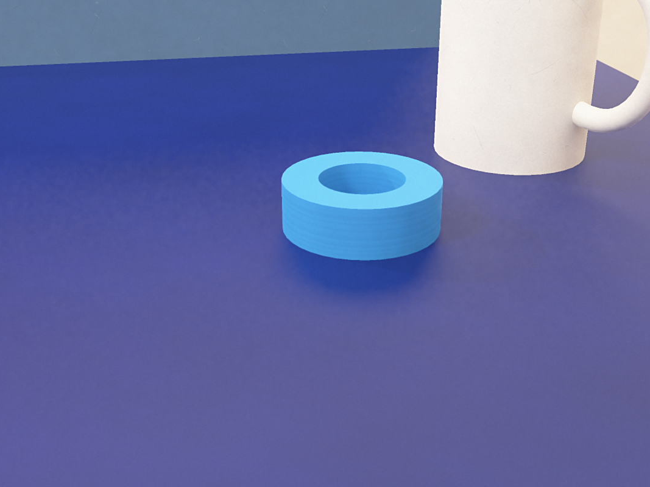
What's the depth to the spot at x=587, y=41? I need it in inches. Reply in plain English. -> The distance between the lens and the spot at x=587, y=41 is 14.7 inches.
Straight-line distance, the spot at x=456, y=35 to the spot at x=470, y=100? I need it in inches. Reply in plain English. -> The Euclidean distance from the spot at x=456, y=35 to the spot at x=470, y=100 measures 1.1 inches.
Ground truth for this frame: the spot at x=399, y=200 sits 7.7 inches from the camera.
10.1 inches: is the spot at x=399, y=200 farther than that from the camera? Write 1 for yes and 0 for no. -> 0
